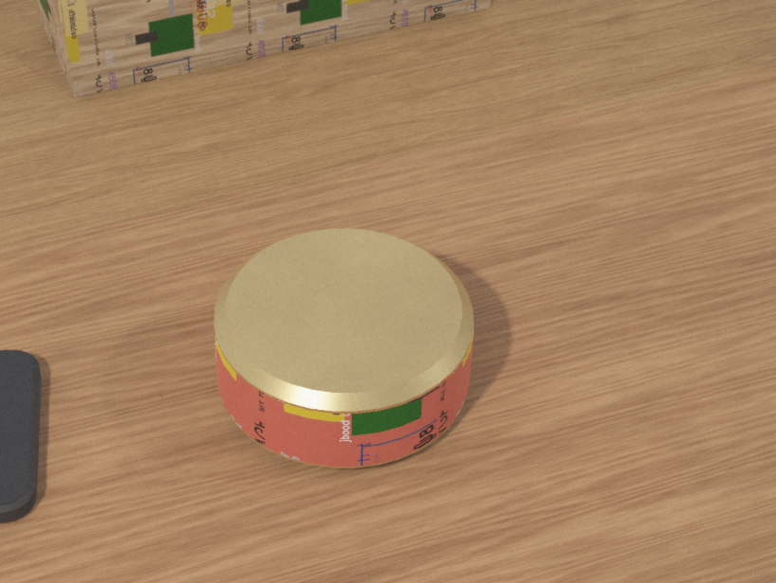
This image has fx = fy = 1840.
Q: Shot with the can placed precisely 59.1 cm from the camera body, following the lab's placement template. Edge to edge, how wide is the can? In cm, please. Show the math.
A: Depth = 59.1 cm (from the question)
Edges: (215, 348), (472, 348)
Size in the image = 472 − 215 = 257 px
Actual size = depth × size in the image ÷ focal length = 59.1 × 257 ÷ 1840 = 8.3 cm
